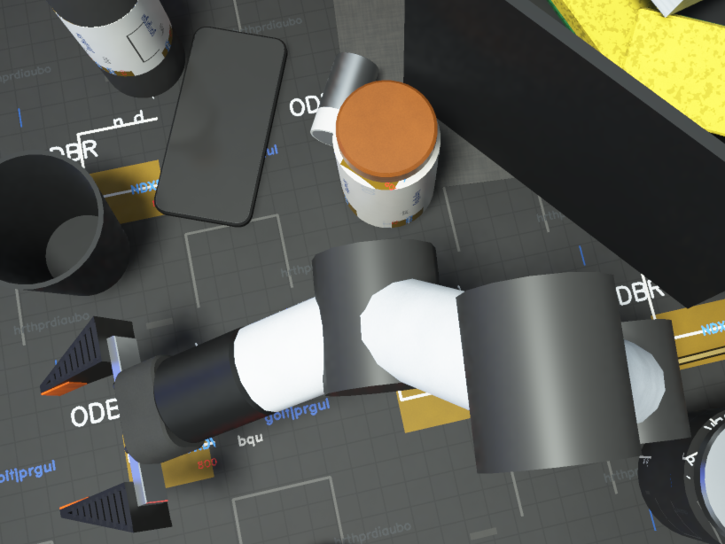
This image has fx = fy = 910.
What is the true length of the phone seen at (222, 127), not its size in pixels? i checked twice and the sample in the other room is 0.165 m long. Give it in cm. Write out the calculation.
Depth ≈ 66.0 cm
Endpoints: (200, 220), (241, 31)
Size in pixels = √((241 - 200)² + (220 - 31)²) = 193 px
Real size = depth · size in pixels / focal length = 66.0 · 193 / 910 = 14.0 cm
